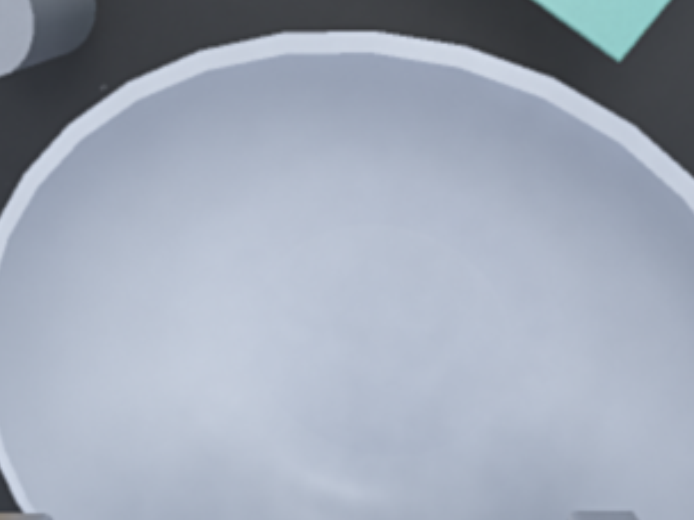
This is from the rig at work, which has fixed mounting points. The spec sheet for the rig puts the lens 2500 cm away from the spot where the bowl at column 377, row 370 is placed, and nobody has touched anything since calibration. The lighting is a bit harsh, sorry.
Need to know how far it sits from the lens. About 19.4 cm, going by the photo. Is 2500 cm a typo?
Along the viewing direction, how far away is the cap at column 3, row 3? 15.2 cm
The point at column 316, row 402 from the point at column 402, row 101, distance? 8.6 cm
